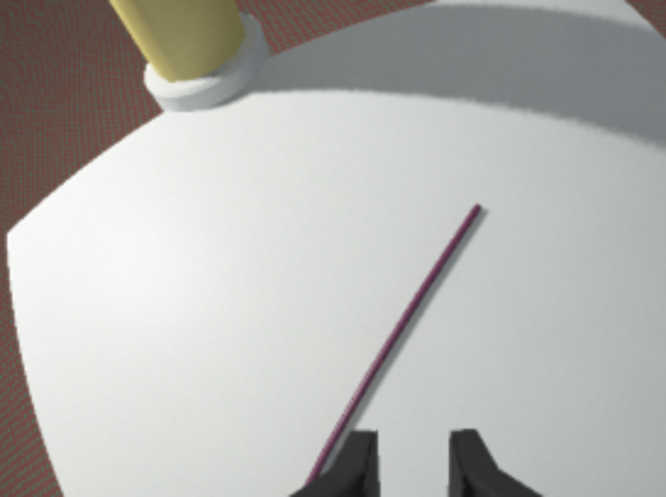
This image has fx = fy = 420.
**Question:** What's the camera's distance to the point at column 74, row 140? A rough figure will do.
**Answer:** I'd estimate 1.34 m.

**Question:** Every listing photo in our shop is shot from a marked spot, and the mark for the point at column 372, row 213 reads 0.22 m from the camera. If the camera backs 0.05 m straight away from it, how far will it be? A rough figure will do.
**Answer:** Going by the figure you gave, it's 0.27 m.

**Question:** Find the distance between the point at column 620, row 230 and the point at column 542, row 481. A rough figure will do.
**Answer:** It comes to 0.15 m.

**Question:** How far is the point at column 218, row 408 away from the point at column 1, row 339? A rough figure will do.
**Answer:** It comes to 1.43 m.

